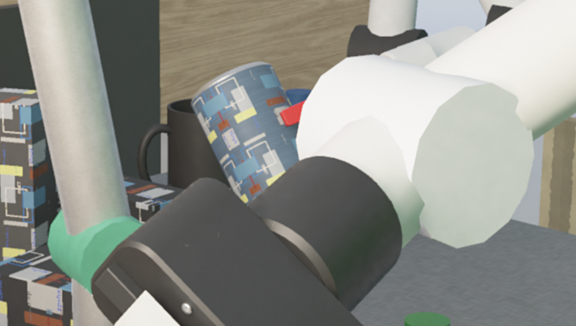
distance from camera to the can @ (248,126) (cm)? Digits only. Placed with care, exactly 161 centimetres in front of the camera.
161

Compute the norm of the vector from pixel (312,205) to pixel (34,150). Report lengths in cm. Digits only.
100.1

